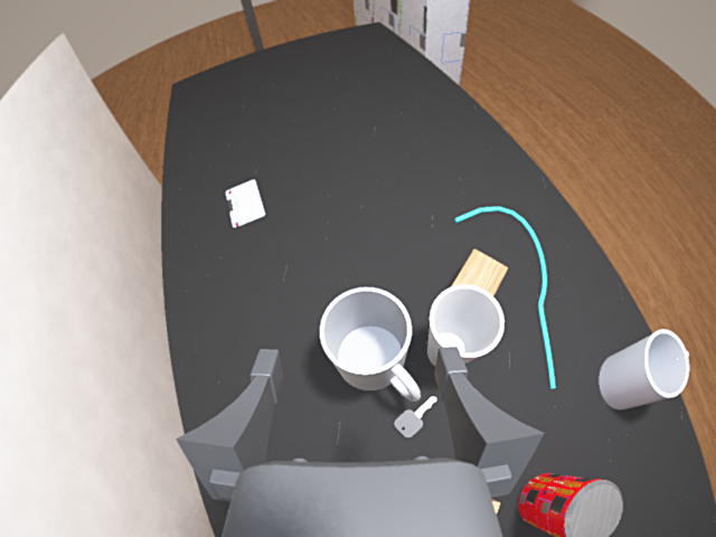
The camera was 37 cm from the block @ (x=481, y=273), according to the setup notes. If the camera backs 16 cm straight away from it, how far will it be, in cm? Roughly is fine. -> 53
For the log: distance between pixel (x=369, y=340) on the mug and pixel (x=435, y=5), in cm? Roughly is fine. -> 127
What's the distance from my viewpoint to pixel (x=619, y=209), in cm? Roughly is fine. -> 135
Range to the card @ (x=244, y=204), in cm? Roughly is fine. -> 52
